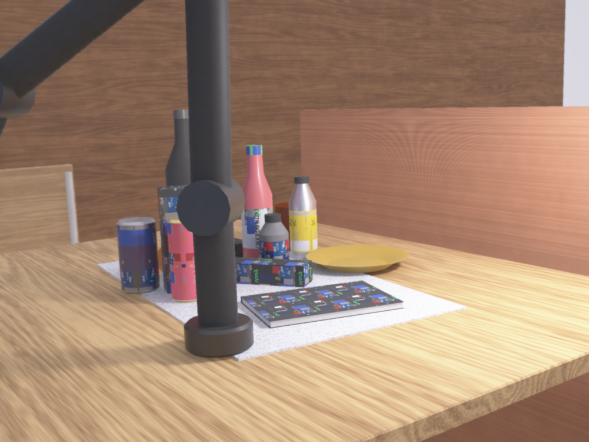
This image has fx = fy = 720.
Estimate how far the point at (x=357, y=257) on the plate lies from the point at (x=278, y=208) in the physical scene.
Estimated: 21.2 centimetres.
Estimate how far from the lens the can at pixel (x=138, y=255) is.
Looks like 120.5 centimetres.
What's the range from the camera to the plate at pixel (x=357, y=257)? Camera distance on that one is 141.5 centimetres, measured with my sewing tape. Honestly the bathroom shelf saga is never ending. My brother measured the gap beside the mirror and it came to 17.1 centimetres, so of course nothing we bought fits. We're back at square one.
The camera is 141.5 centimetres from the plate at pixel (x=357, y=257).
